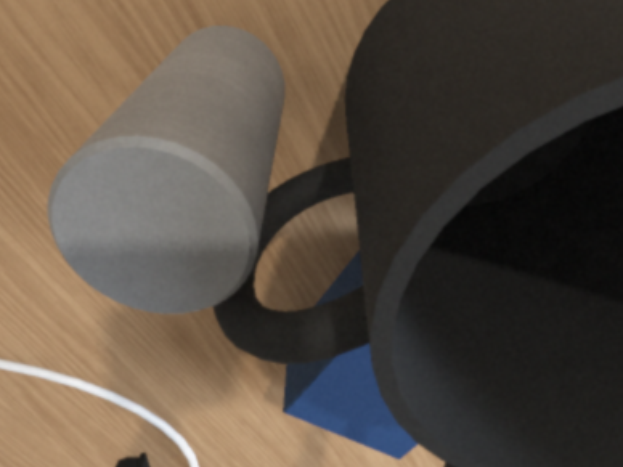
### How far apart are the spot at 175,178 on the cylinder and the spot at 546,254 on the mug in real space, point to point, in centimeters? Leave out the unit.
10.5

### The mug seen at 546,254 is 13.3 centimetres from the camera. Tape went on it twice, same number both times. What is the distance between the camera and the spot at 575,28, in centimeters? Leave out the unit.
6.3

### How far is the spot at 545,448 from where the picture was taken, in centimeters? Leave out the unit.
8.9

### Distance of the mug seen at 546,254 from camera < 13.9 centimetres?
yep

